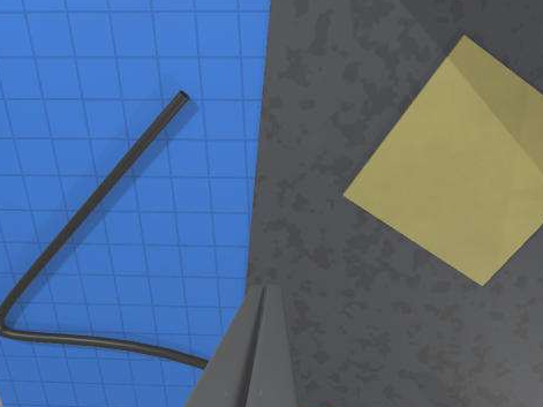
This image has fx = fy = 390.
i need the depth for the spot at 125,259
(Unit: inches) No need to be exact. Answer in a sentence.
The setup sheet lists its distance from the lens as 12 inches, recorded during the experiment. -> The depth is 12 inches.
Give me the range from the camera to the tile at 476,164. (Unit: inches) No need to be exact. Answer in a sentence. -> The depth is 9 inches.
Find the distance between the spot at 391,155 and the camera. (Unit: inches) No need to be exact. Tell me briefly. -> Depth: 10 inches.
